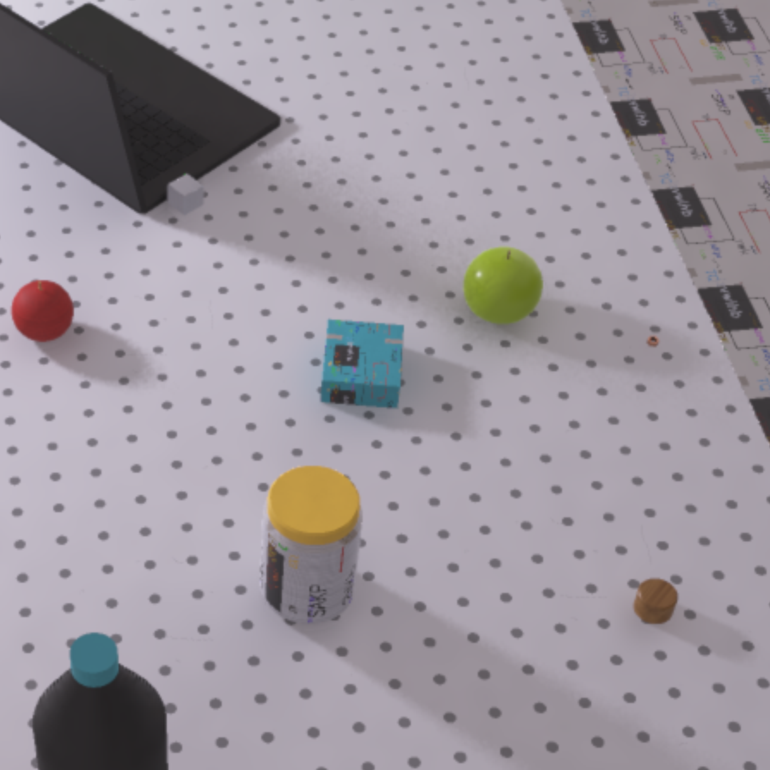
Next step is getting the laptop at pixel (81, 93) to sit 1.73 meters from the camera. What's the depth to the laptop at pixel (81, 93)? About 1.68 meters.
